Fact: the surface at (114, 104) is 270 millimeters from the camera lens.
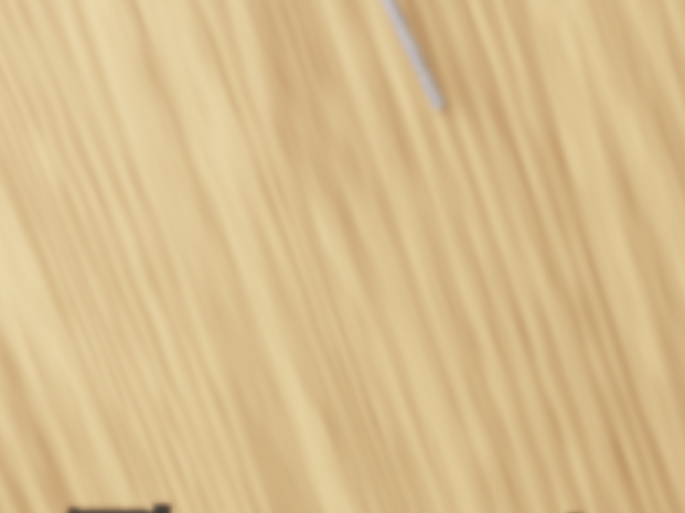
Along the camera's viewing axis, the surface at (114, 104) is 270 millimeters out.
